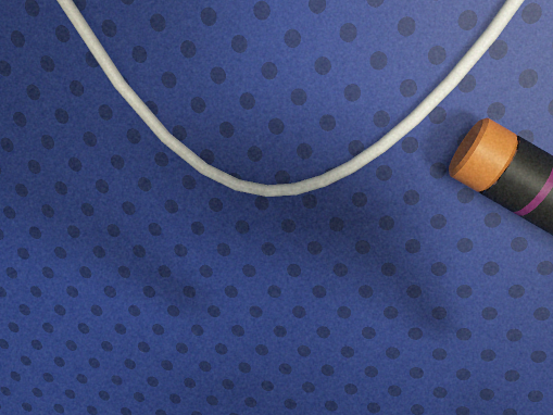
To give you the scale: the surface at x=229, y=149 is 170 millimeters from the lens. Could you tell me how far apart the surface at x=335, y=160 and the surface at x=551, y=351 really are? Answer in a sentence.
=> I get 114 millimeters.
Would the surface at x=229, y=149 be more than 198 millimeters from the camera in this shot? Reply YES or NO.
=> NO
